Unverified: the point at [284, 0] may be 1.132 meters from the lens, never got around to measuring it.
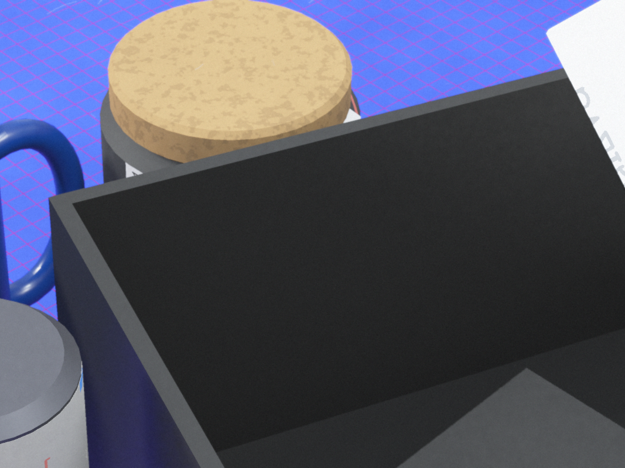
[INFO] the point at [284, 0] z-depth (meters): 0.863
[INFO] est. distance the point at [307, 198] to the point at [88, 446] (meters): 0.099
